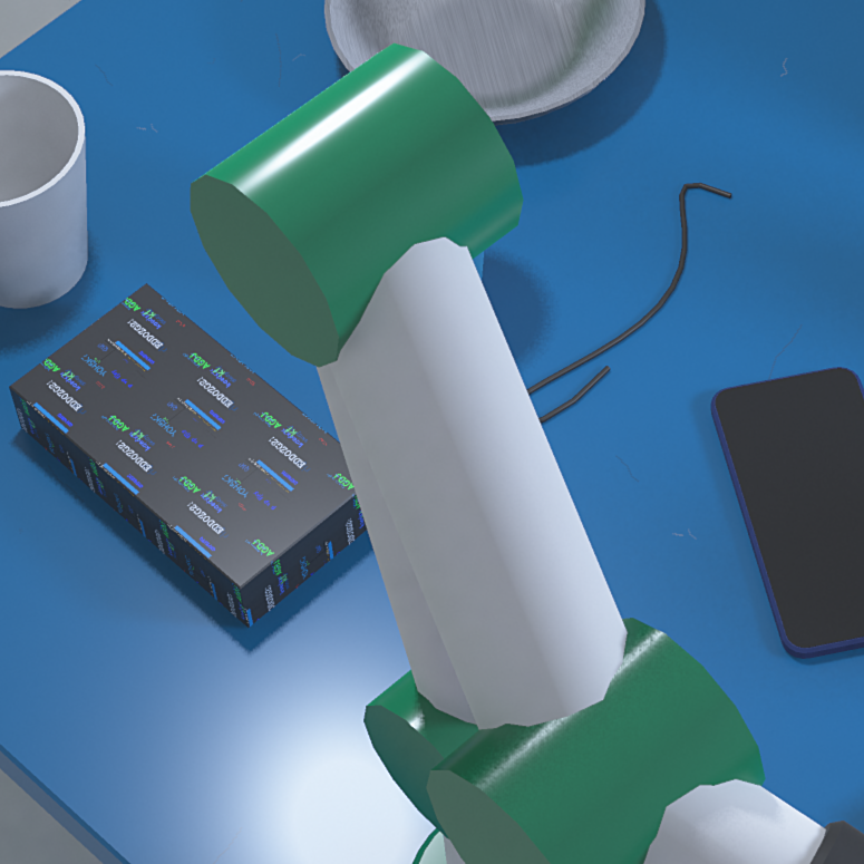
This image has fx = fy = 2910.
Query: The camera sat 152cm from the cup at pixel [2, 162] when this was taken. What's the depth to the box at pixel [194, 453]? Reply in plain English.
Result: 141cm from the camera.
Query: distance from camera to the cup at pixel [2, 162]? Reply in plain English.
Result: Using the given value, 152cm.
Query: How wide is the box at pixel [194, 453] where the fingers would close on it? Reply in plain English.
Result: 10cm
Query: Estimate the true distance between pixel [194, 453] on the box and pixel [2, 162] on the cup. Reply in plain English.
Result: Straight line: 22cm.
